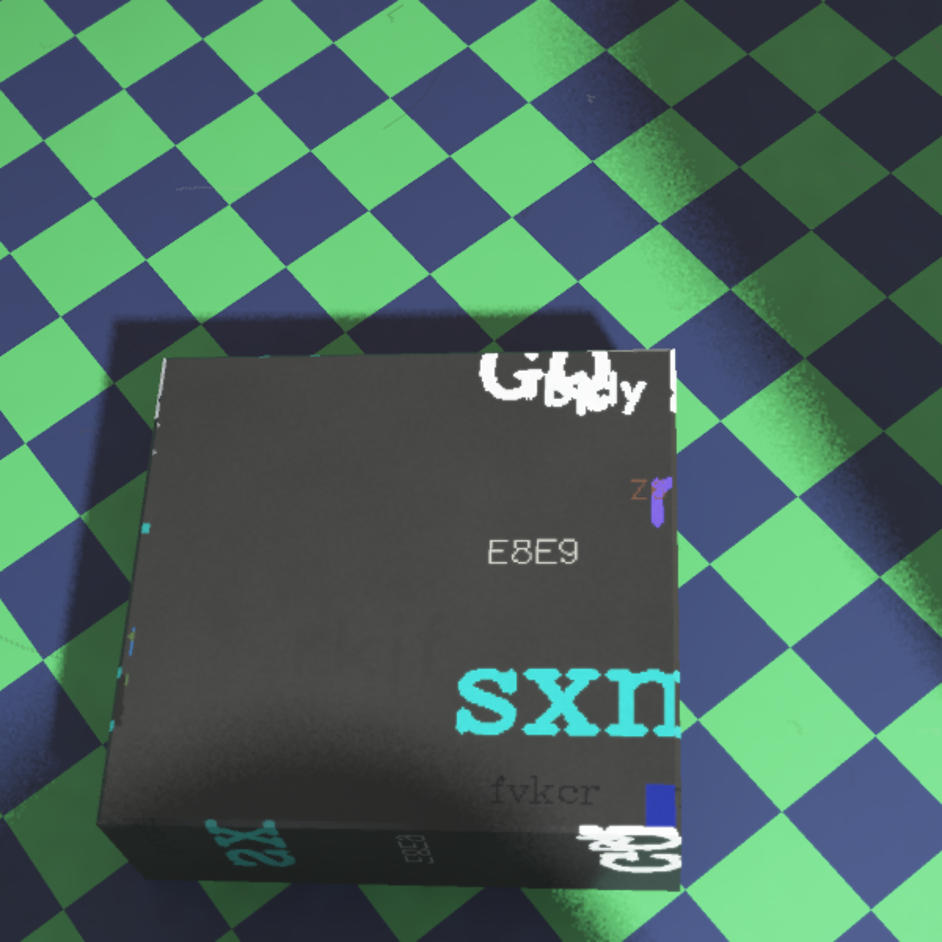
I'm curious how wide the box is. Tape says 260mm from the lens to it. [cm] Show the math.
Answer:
Distance = 26.0 cm (given)
Edges: (126, 620), (677, 620)
Size in the image = 677 - 126 = 551 px
Focal length ≈ 1800 px
True size = distance · size in the image / focal length = 26.0 · 551 / 1800 = 8.0 cm
